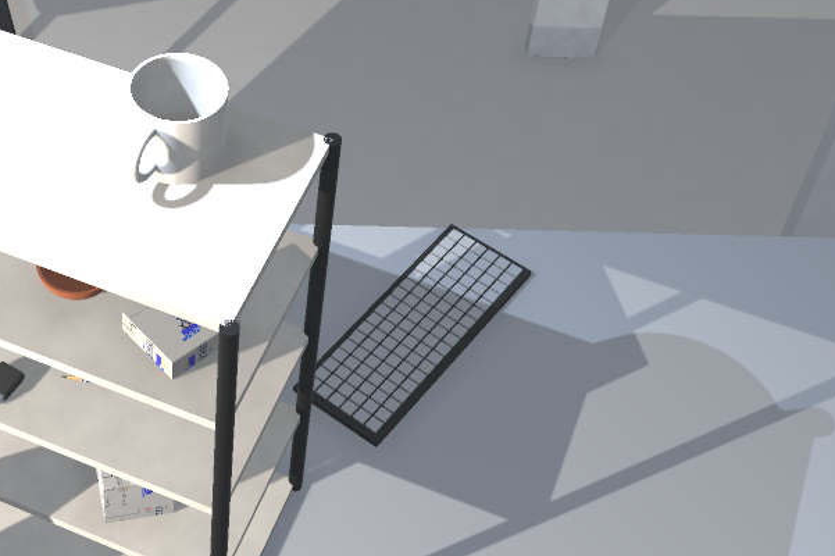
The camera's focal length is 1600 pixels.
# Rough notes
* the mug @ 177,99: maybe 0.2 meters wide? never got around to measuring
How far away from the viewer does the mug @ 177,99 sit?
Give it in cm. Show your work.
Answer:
Real size ≈ 8.8 cm
Opposite edges: (128, 118), (227, 118)
Apparent size = 227 - 128 = 99 px
Distance from the camera = focal length · real size / apparent size = 1600 · 8.8 / 99 = 142.2 cm
